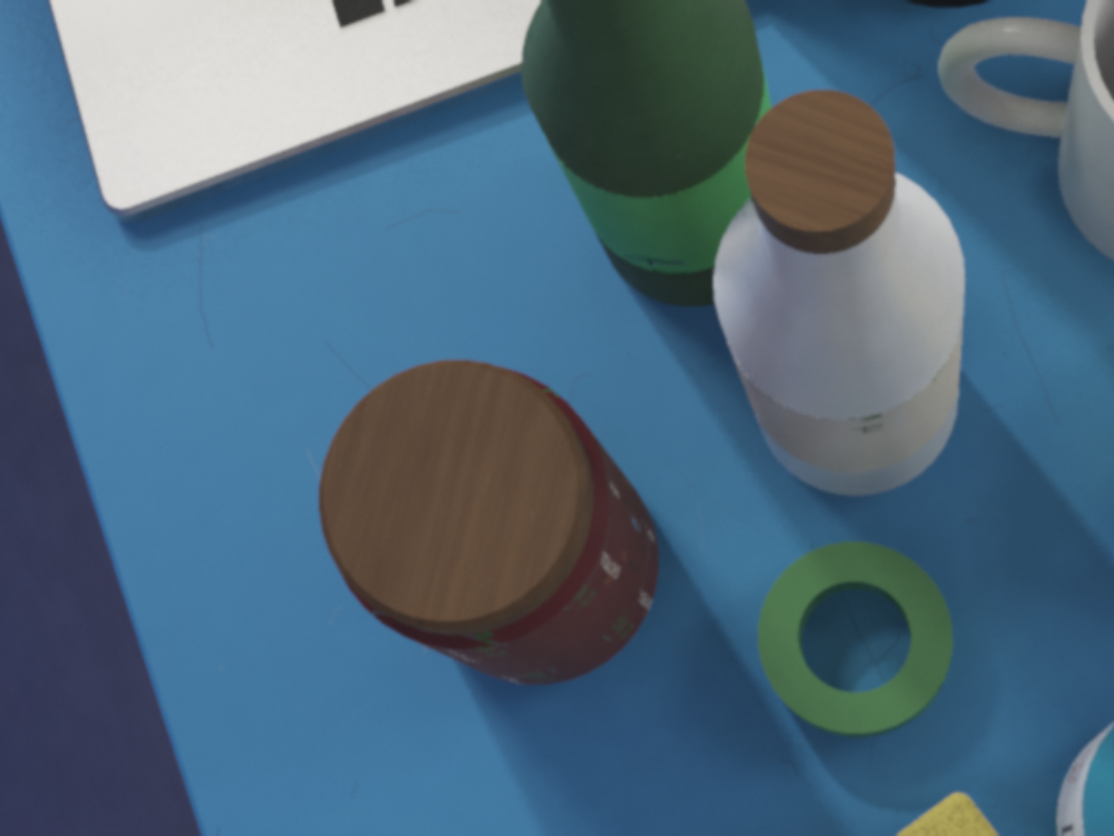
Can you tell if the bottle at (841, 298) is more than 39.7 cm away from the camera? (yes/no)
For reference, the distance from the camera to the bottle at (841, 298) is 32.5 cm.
No.
